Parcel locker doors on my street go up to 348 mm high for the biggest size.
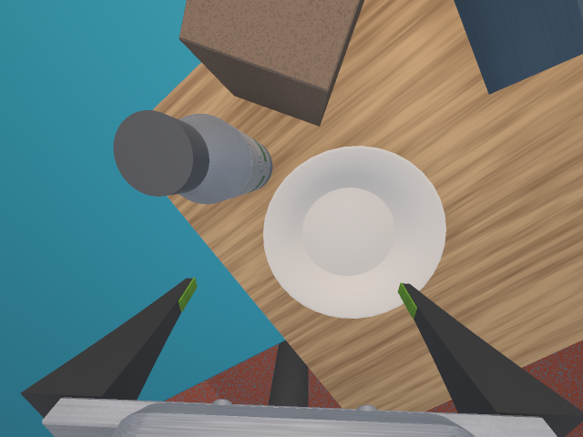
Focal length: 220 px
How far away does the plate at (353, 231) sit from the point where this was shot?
201 mm
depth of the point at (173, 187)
80 mm
